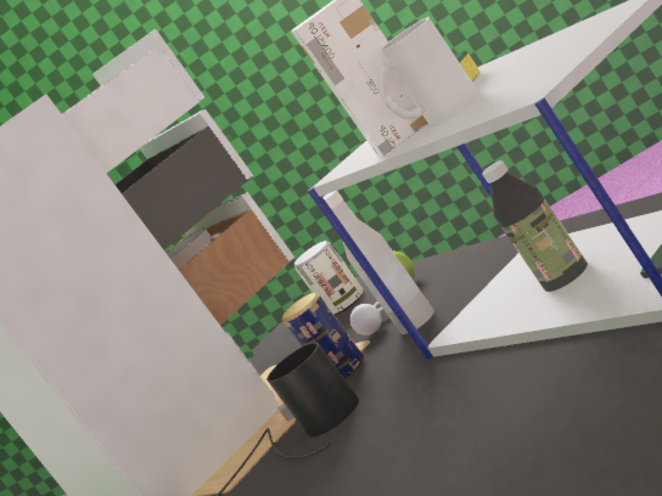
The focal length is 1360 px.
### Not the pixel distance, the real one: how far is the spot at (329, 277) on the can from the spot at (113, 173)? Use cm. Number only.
303

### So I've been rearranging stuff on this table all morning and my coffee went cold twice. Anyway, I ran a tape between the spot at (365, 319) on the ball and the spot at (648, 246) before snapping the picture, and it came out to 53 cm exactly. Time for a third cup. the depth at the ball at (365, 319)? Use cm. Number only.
201

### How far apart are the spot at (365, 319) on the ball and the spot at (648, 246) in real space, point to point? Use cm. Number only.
53

